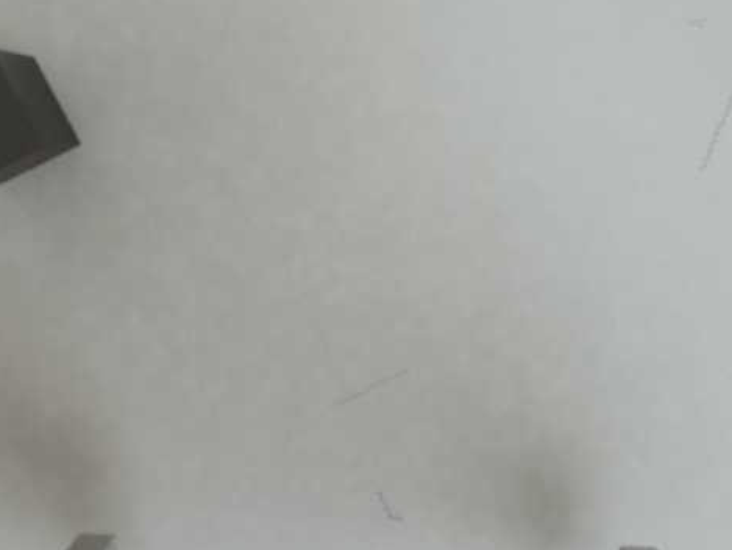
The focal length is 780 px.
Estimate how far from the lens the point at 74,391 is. 0.151 meters
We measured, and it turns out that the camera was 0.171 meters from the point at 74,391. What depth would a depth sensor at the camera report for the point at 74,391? 0.171 meters
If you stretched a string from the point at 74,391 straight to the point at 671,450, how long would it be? 0.134 meters
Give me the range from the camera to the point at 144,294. 0.167 meters
